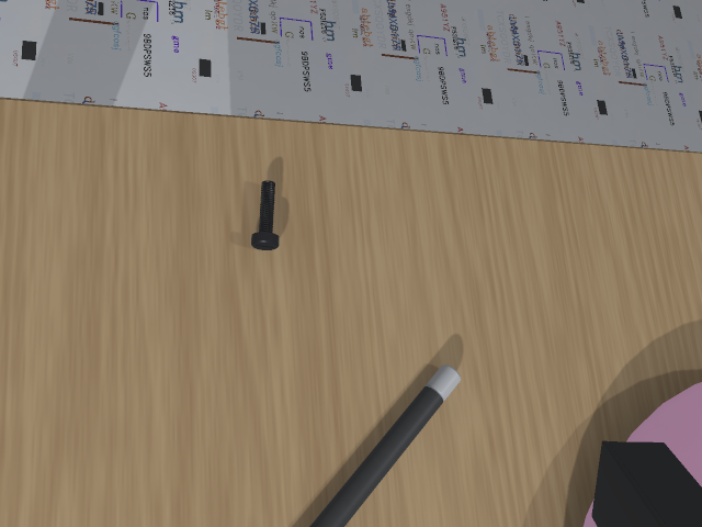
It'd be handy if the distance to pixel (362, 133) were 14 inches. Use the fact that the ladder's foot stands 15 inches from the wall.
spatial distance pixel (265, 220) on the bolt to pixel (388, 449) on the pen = 4 inches
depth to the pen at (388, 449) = 10 inches
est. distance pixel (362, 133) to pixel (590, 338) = 6 inches
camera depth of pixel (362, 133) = 12 inches
